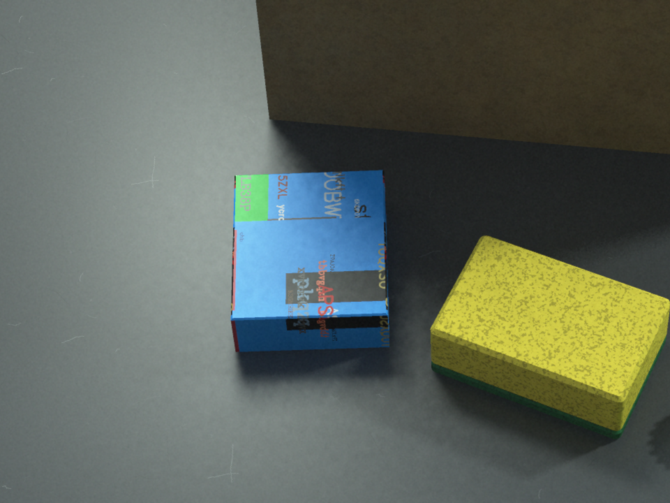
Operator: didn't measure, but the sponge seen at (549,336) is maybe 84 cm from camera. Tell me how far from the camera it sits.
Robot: 98.7 cm
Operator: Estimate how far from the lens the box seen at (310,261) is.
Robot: 102.5 cm
